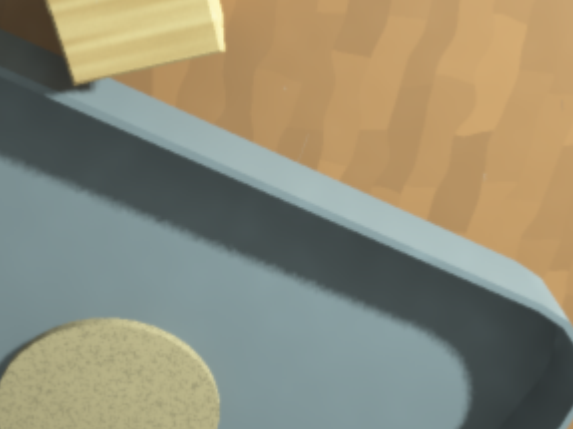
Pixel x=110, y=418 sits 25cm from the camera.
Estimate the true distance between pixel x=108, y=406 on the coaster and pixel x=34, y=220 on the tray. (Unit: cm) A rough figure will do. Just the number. 6
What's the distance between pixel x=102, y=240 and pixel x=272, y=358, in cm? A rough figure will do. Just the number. 6
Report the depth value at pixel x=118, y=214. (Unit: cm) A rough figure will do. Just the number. 22
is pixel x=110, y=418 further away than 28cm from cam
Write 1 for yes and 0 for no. 0
